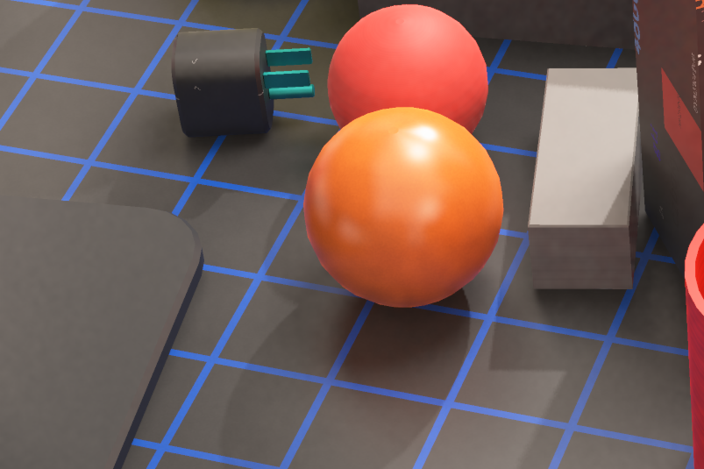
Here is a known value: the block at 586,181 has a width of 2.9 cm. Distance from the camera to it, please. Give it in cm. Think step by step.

Physical size = 2.9 cm (your figure)
Edge pixels: (534, 174), (641, 183)
Apparent size = sqrt((641 - 534)^2 + (183 - 174)^2) = 107 px
Focal length: about 2980 px
Depth = focal length * physical size / apparent size = 2980 * 2.9 / 107 = 80.8 cm
